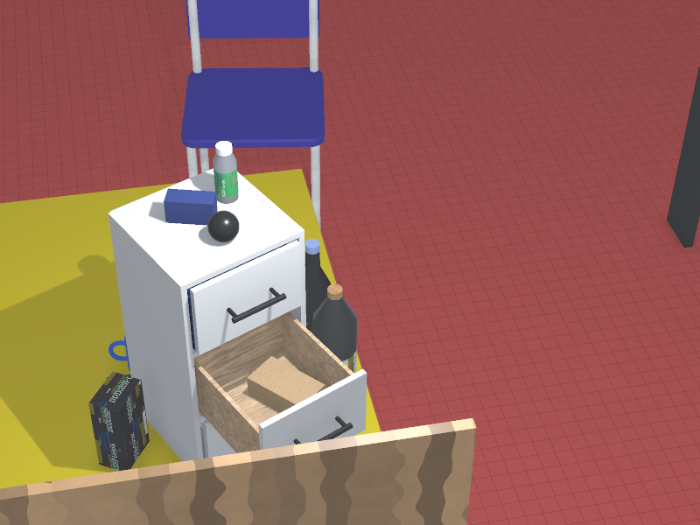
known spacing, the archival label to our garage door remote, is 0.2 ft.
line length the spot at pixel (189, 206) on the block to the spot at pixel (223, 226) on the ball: 0.3 ft
